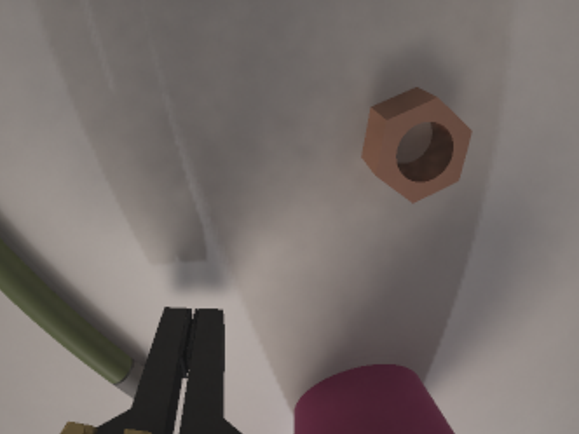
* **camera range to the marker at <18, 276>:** 0.111 m
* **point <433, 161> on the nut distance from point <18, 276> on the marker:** 0.133 m
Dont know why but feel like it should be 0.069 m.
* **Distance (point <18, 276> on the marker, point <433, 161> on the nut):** 0.133 m
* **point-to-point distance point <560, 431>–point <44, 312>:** 0.367 m
